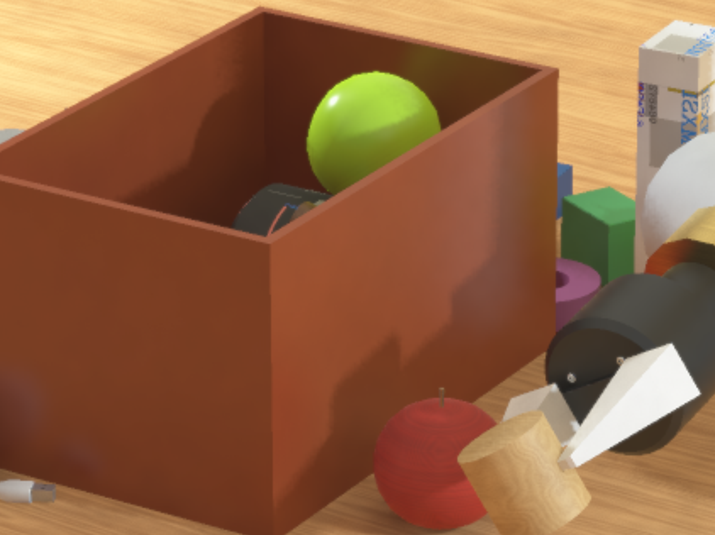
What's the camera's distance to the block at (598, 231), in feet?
9 ft
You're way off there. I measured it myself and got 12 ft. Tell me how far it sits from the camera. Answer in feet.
12 ft
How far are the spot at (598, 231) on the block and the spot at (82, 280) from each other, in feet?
1.8 ft
